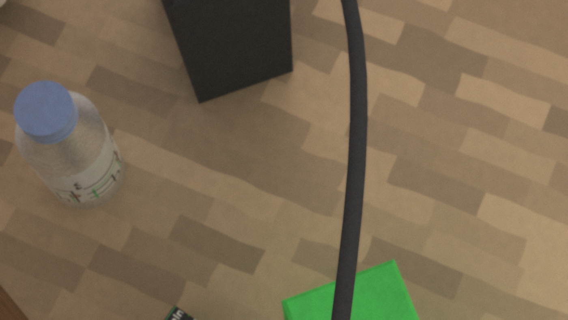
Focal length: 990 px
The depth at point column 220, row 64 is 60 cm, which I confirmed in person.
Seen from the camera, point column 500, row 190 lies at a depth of 62 cm.
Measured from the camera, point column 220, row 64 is 60 cm away.
